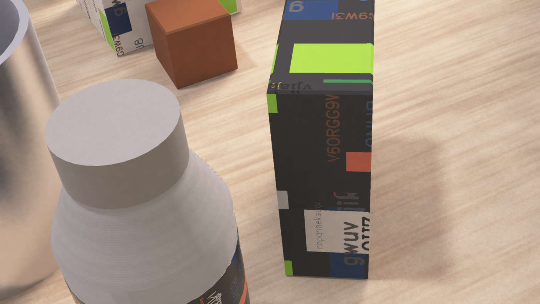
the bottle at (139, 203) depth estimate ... 14.8cm
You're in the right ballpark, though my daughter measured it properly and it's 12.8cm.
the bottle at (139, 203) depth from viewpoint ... 12.8cm
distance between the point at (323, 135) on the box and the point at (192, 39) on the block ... 12.1cm
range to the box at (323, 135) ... 16.9cm
